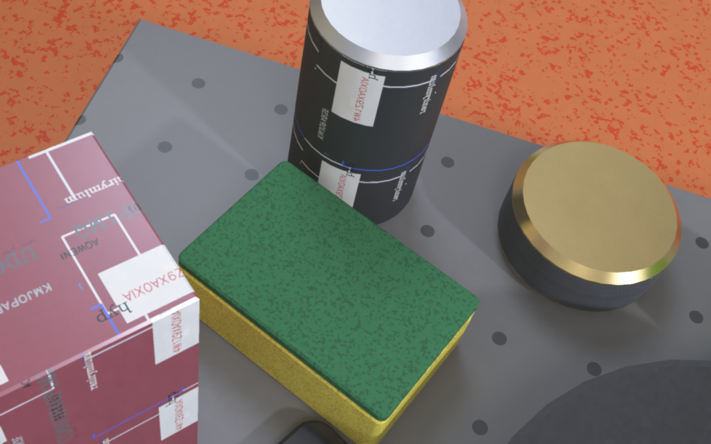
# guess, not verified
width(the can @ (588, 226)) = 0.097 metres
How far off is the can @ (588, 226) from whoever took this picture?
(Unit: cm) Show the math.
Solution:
True size ≈ 8.2 cm
Edges: (512, 183), (664, 269)
Apparent size = √((664 − 512)² + (269 − 183)²) = 175 px
Focal length ≈ 930 px
Distance from the camera = focal length × true size ÷ apparent size = 930 × 8.2 ÷ 175 = 43.6 cm
